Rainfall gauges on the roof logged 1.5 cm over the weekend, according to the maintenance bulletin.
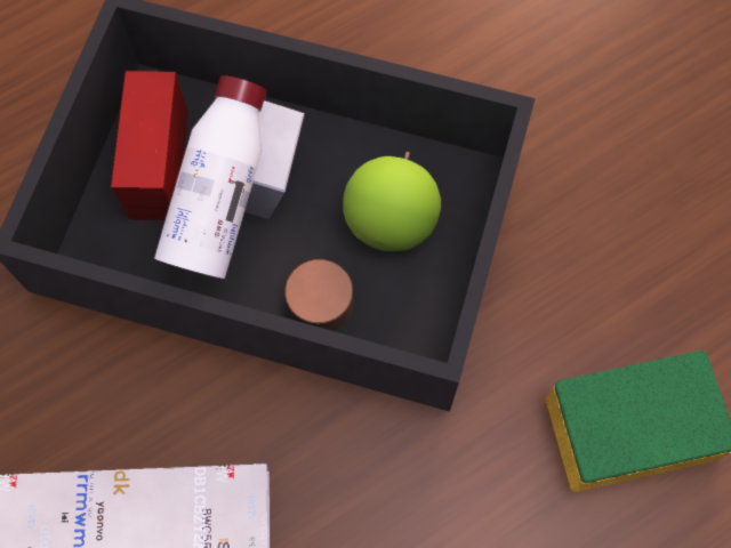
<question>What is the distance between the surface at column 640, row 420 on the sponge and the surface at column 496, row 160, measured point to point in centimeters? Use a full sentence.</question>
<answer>In the real scene, the surface at column 640, row 420 on the sponge and the surface at column 496, row 160 are separated by 21.6 cm, point to point.</answer>
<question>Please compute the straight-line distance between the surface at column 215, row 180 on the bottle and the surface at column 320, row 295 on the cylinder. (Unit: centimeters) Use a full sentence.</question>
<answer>A straight line from the surface at column 215, row 180 on the bottle to the surface at column 320, row 295 on the cylinder would be 11 cm long.</answer>
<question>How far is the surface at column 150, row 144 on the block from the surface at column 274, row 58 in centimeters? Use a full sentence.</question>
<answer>Between the surface at column 150, row 144 on the block and the surface at column 274, row 58, the distance is 10.4 cm.</answer>
